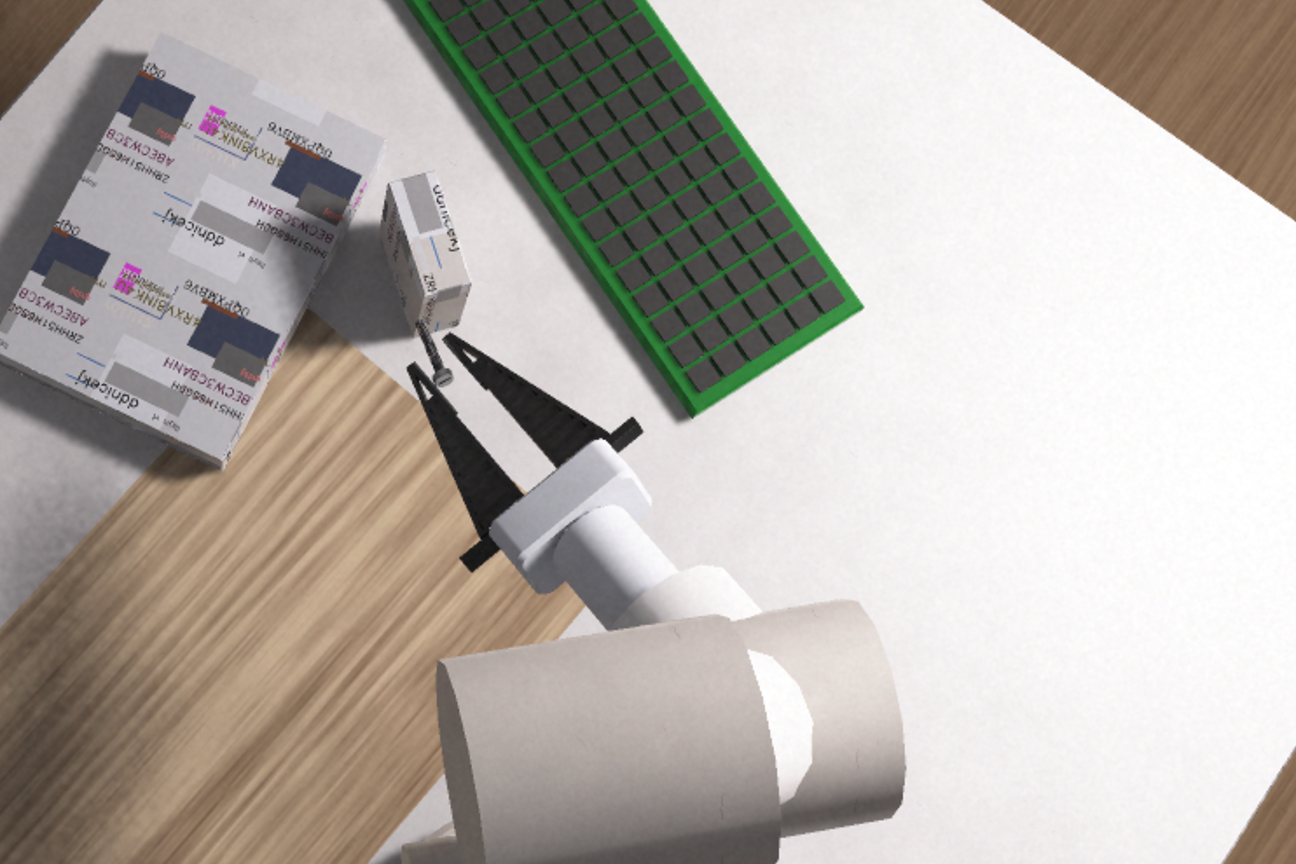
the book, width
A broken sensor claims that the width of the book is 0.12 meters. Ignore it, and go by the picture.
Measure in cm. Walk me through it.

Depth ≈ 142.9 cm
Edges: (74, 190), (304, 308)
Size in the image = √((304 − 74)² + (308 − 190)²) = 259 px
Focal length ≈ 2380 px
Actual size = depth × size in the image ÷ focal length = 142.9 × 259 ÷ 2380 = 15.6 cm
